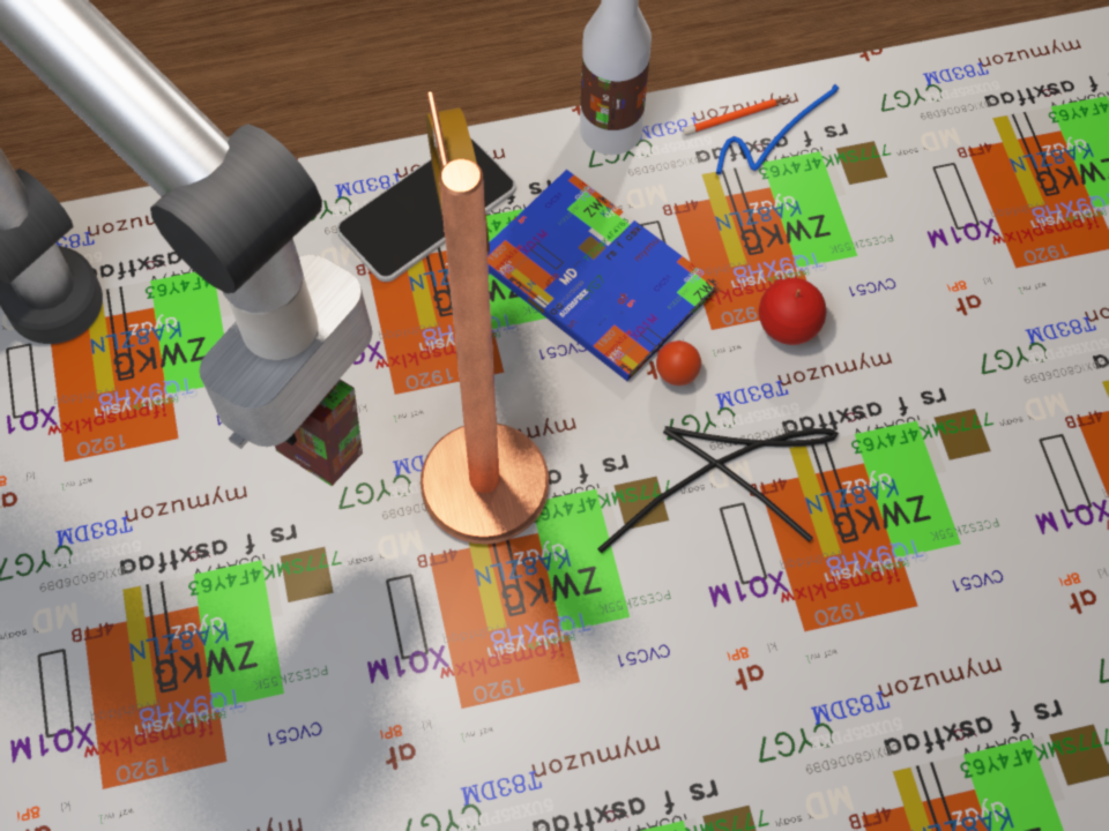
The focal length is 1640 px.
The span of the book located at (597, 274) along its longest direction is 18 centimetres.
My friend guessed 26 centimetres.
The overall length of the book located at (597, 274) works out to 18 centimetres.
